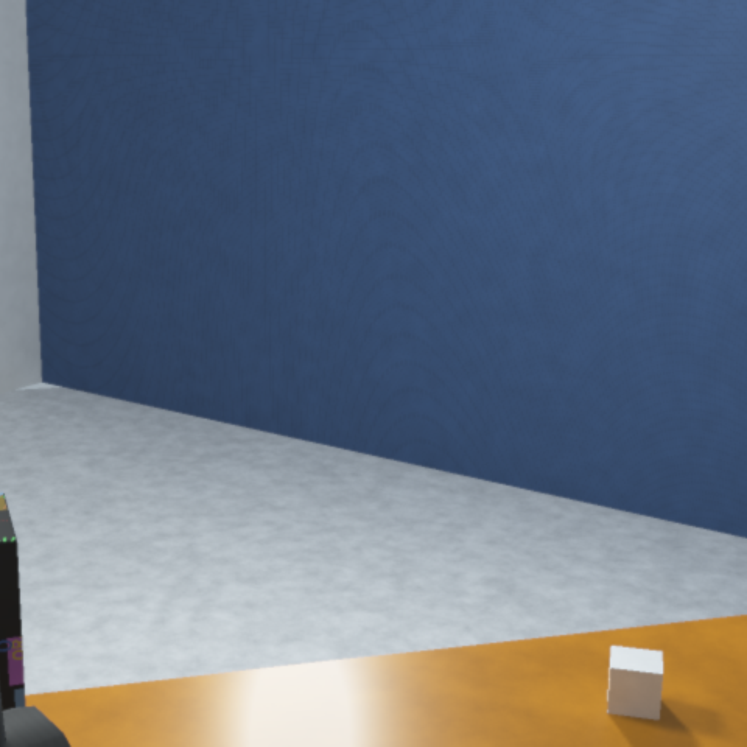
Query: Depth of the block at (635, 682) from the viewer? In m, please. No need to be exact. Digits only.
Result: 0.8
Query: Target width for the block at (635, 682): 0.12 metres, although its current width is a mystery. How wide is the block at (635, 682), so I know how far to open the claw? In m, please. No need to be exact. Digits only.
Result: 0.03
